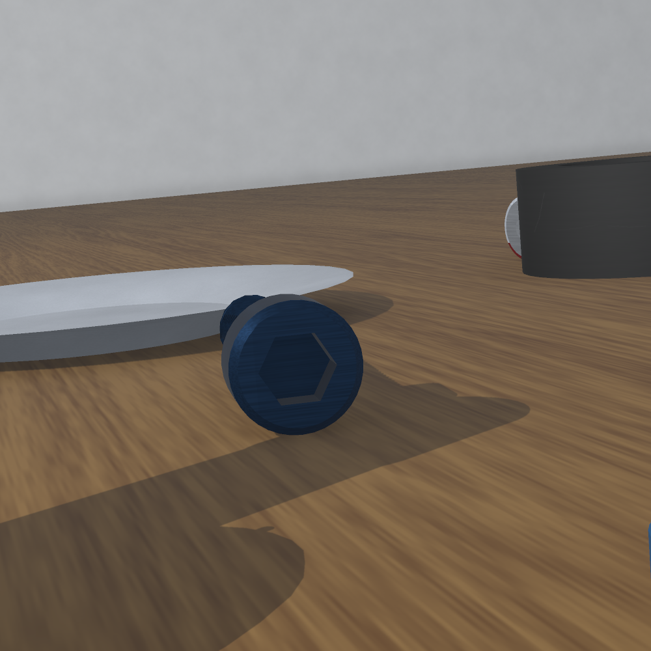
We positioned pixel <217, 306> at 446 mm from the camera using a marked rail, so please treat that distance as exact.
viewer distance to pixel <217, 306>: 446 mm.
